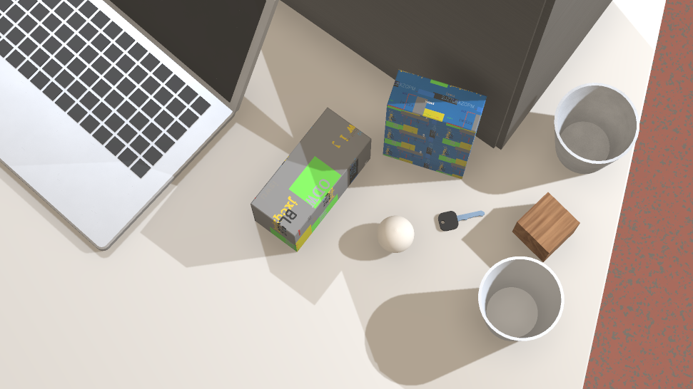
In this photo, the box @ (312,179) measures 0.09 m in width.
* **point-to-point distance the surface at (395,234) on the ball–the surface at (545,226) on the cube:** 0.2 m
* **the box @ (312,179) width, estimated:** 0.09 m
